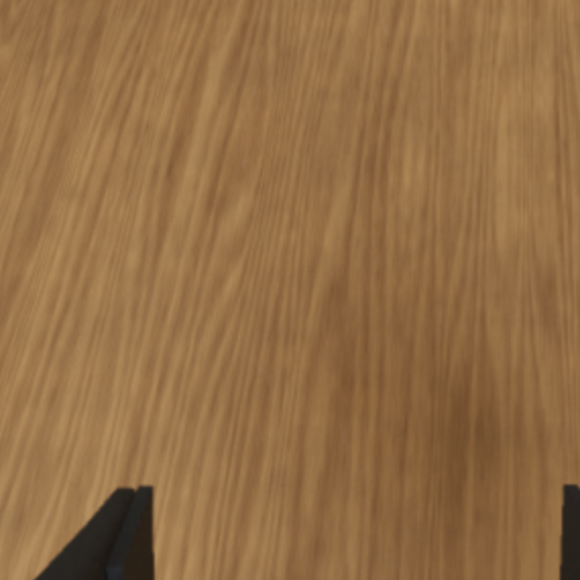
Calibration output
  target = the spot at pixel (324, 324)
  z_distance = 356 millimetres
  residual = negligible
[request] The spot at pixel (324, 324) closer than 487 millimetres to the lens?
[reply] Yes.
